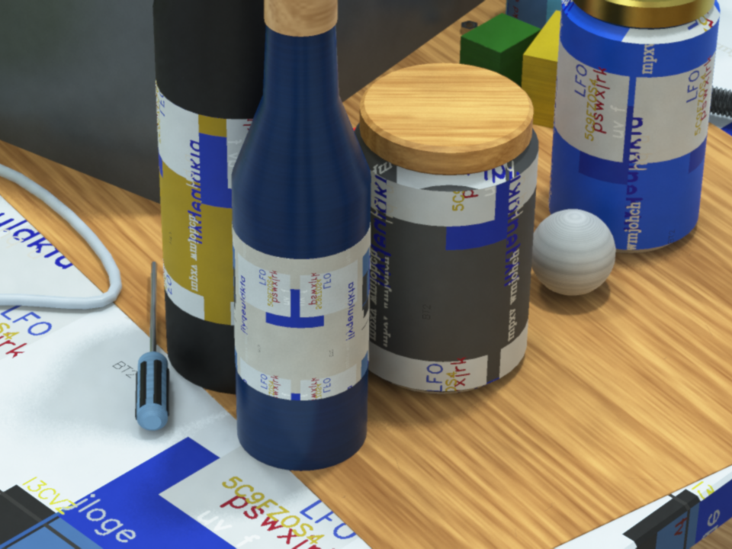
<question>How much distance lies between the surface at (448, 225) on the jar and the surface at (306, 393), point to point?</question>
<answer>about 9.8 cm</answer>
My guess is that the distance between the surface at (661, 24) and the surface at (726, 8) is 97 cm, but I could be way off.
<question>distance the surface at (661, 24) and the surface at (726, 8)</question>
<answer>about 31.2 cm</answer>
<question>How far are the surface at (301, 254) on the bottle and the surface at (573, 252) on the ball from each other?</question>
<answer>about 20.1 cm</answer>
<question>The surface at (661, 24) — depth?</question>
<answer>about 117.4 cm</answer>
